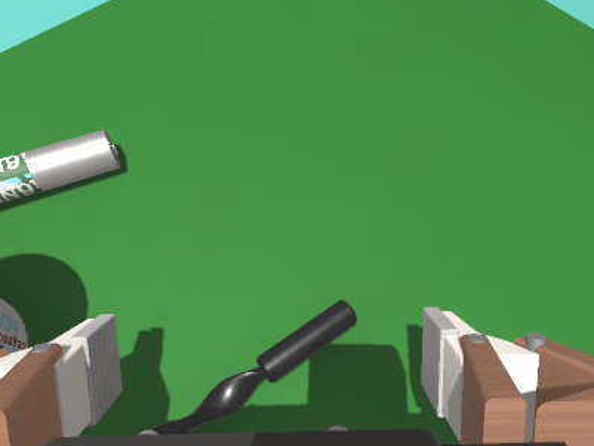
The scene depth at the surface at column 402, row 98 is 9.4 inches.
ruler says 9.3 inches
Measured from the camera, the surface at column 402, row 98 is 9.3 inches away.
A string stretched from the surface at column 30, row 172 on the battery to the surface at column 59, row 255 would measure 1.5 inches.
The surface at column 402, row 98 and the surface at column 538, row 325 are 5.3 inches apart.
